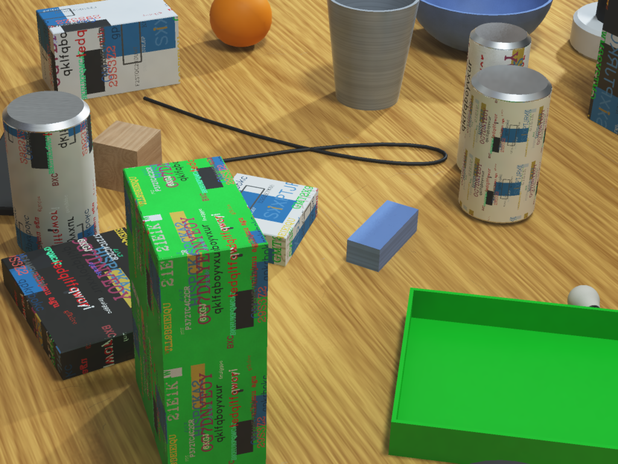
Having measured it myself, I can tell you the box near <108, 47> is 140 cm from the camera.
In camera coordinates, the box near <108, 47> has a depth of 140 cm.
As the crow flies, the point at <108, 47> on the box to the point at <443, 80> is 41 cm.
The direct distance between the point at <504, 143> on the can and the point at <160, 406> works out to 46 cm.
